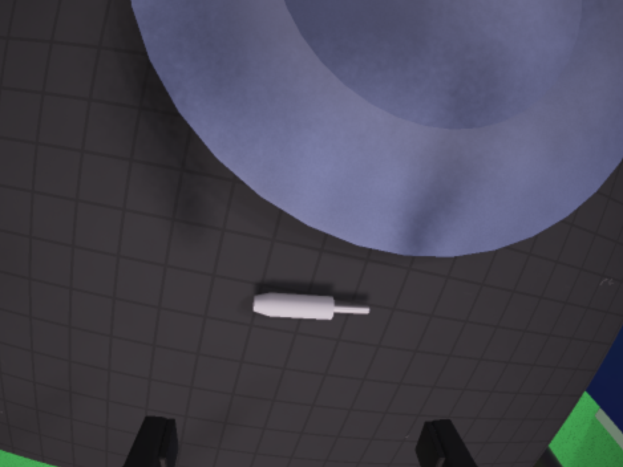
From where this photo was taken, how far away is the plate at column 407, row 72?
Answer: ~167 mm
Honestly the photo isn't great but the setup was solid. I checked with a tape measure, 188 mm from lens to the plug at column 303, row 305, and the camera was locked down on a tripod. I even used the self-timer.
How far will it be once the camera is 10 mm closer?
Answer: 178 mm
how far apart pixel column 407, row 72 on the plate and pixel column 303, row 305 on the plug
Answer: ~107 mm
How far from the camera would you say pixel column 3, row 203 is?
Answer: ~161 mm
